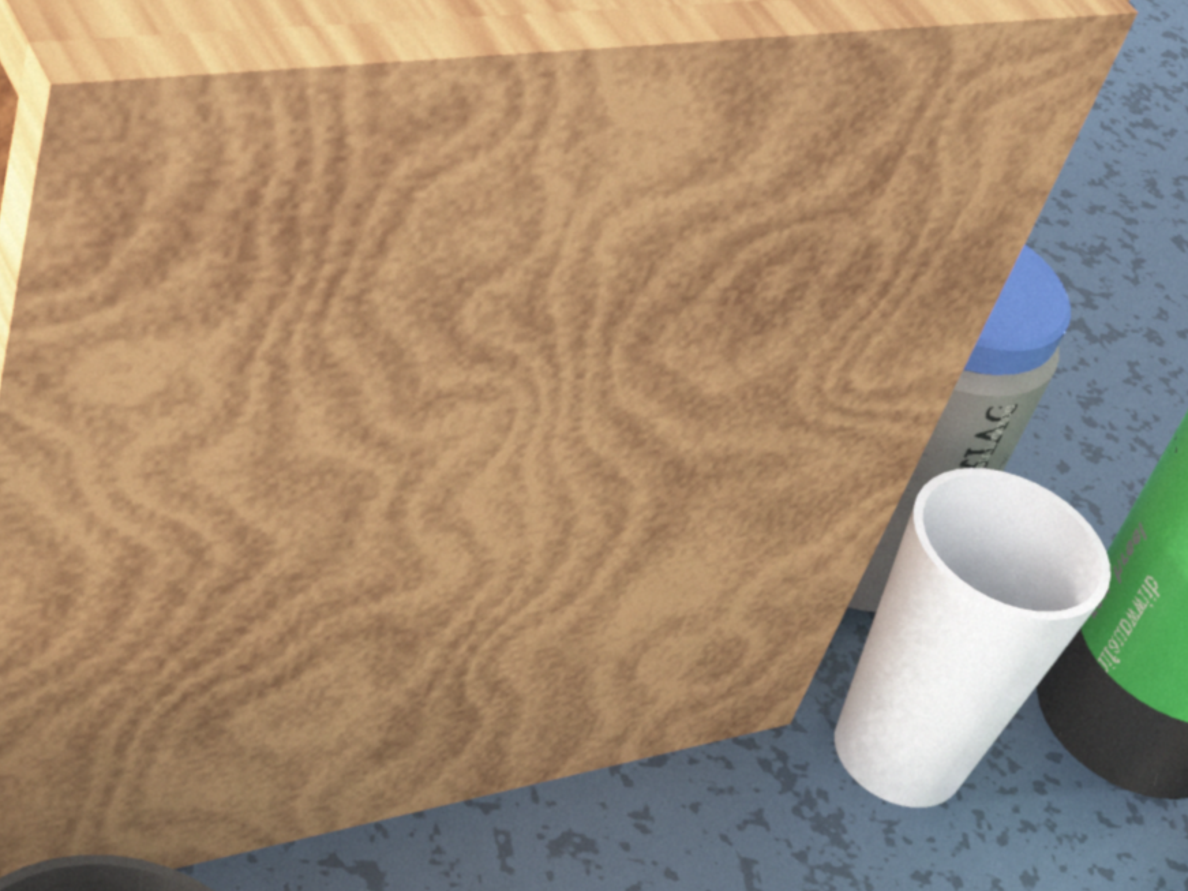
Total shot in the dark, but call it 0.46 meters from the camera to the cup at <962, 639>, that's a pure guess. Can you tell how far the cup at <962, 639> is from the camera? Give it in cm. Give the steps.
True span ≈ 11.8 cm
Edges: (844, 765), (1050, 493)
Span in the image = sqrt((1050 - 844)^2 + (765 - 493)^2) = 341 px
Focal length ≈ 2530 px
Depth = focal length * true span / span in the image = 2530 * 11.8 / 341 = 87.5 cm
